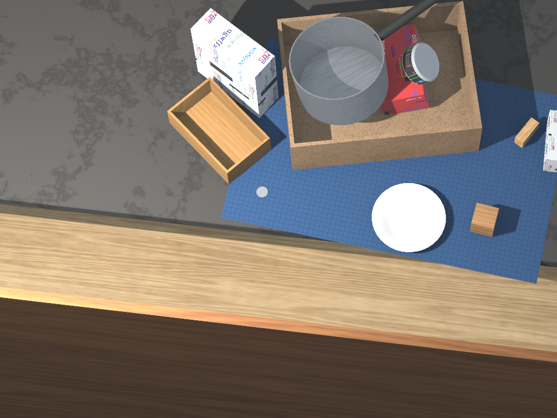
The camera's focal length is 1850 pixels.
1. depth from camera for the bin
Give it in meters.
3.97 m
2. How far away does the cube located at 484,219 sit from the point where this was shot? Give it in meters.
3.84 m
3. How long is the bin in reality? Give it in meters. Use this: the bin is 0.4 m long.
0.4 m
